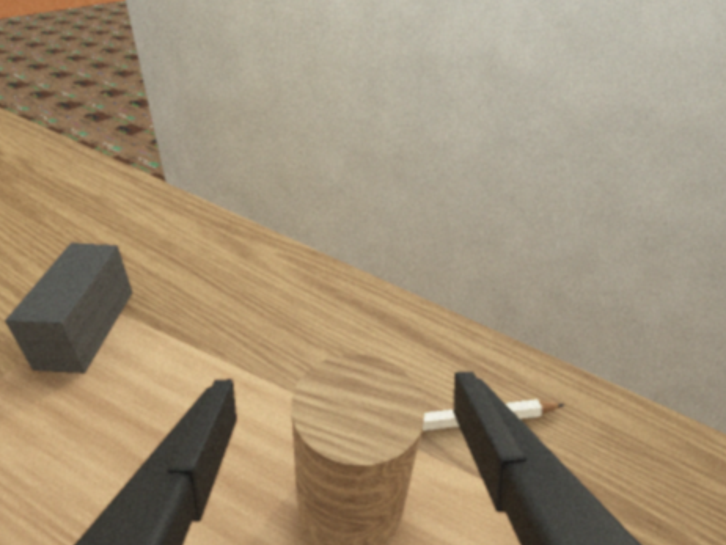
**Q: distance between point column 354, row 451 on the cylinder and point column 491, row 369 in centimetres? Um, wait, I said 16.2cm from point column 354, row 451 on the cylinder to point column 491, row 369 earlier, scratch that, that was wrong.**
15.1

